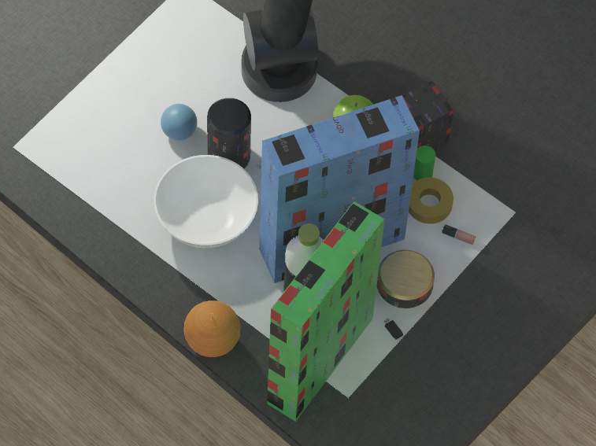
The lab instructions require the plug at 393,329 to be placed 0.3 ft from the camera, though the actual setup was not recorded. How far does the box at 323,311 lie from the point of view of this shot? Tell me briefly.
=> It's 10.6 ft away.
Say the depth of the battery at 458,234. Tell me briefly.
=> 11.8 ft, roughly.
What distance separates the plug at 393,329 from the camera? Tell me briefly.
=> Somewhere near 11.5 ft.
